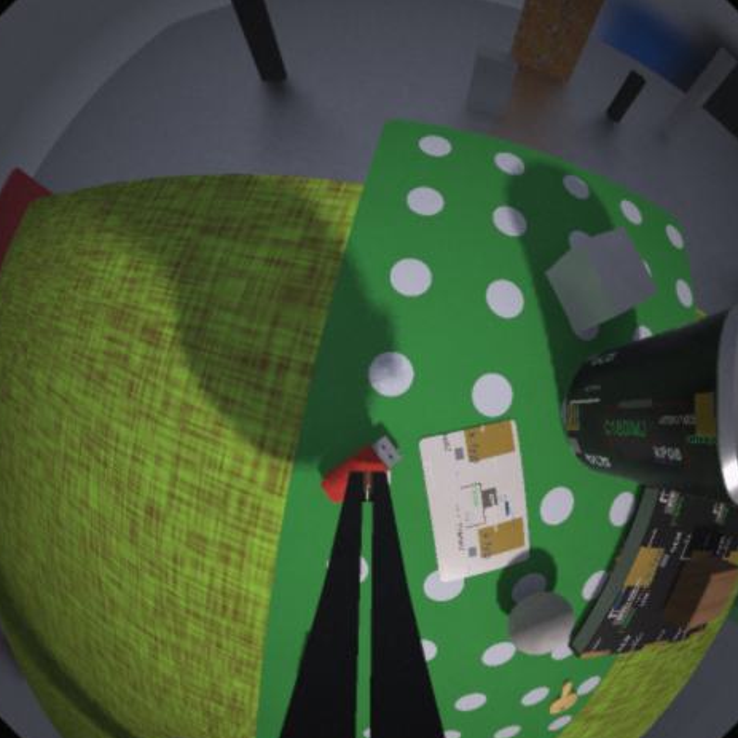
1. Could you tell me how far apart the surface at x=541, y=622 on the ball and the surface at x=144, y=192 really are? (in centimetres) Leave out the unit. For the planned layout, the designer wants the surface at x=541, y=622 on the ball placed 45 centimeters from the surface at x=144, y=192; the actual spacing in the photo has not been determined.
41.5
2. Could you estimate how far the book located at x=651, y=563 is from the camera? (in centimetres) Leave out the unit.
12
